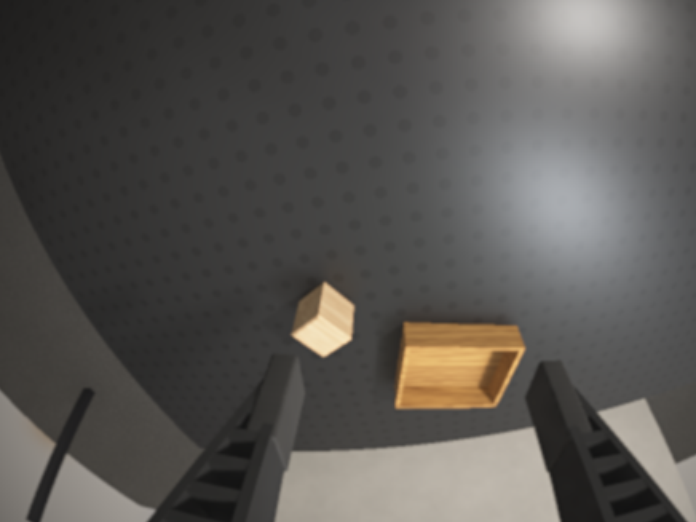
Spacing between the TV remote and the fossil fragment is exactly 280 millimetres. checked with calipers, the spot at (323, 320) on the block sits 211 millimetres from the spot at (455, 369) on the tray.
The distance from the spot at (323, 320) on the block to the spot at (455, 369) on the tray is 211 millimetres.
